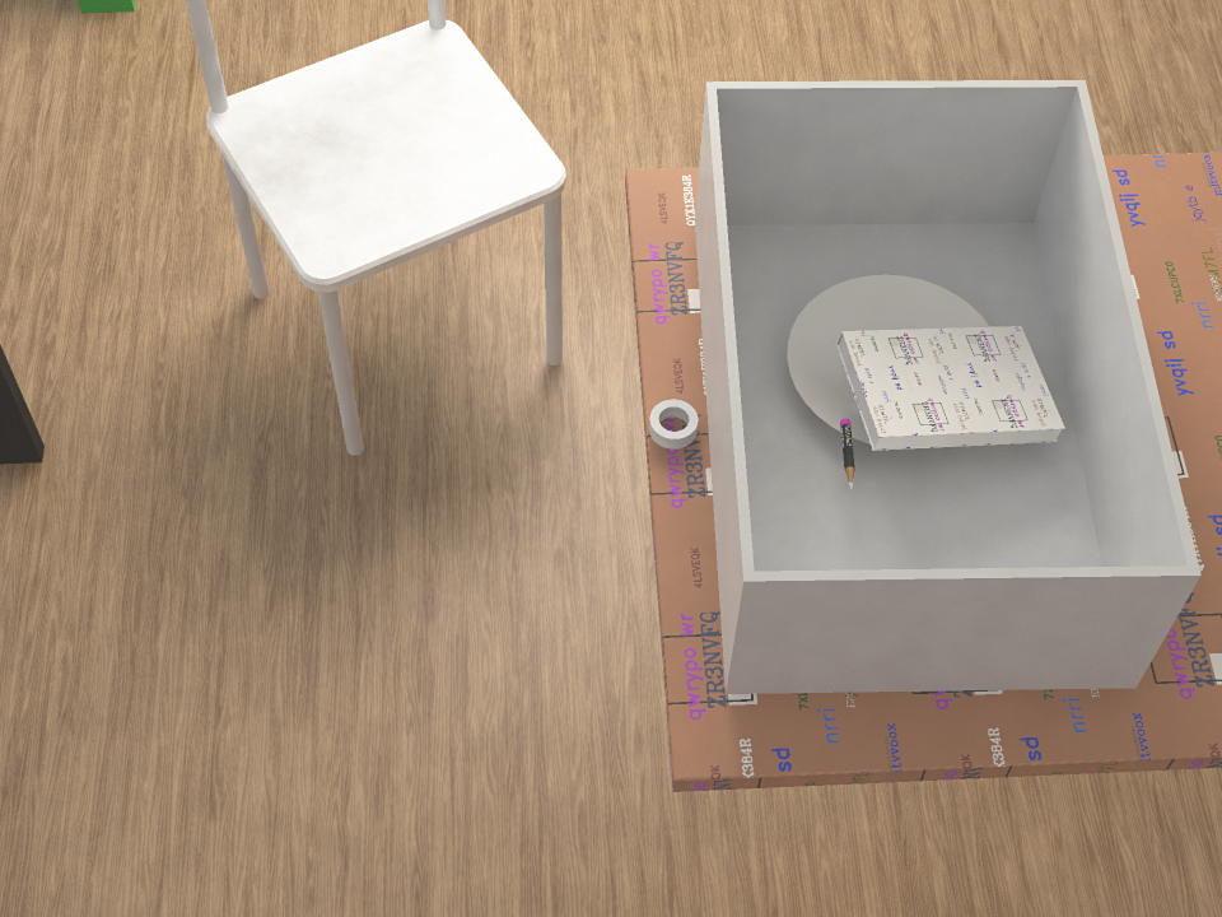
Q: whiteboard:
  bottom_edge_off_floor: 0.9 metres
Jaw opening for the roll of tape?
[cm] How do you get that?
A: Depth ≈ 191.2 cm
Opposite edges: (649, 424), (696, 424)
Apparent size = 696 − 649 = 47 px
Focal length ≈ 1820 px
Actual size = depth × apparent size ÷ focal length = 191.2 × 47 ÷ 1820 = 4.9 cm
